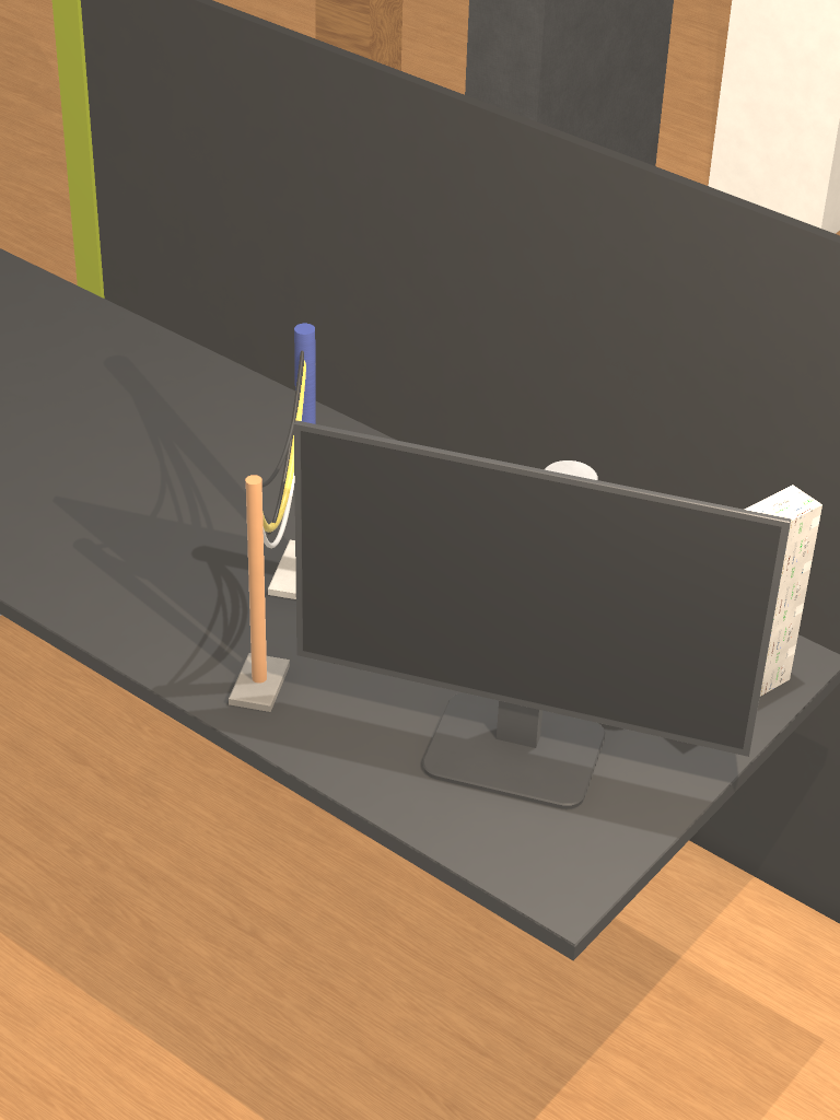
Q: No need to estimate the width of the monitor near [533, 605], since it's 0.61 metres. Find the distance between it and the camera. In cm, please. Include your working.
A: Actual size = 61.0 cm (from the question)
Opposite edges: (296, 588), (762, 680)
Size in pixels = √((762 - 296)² + (680 - 588)²) = 475 px
Focal length ≈ 2060 px
Depth = focal length · actual size / size in pixels = 2060 · 61.0 / 475 = 264.5 cm
